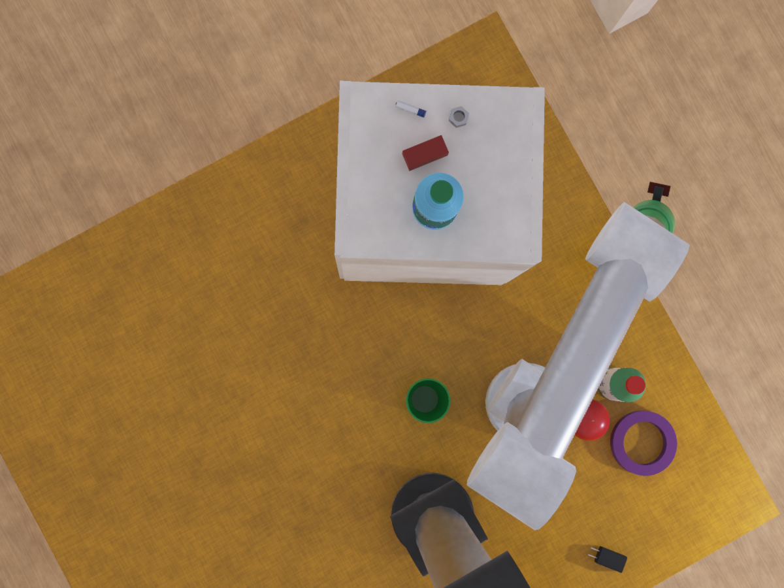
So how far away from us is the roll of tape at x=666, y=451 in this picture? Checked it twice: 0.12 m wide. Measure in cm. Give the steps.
Real size: about 12.0 cm (from the question)
Edges: (610, 442), (676, 442)
Apparent size = 676 - 610 = 66 px
Focal length: about 1140 px
Distance = focal length * real size / apparent size = 1140 * 12.0 / 66 = 207.3 cm
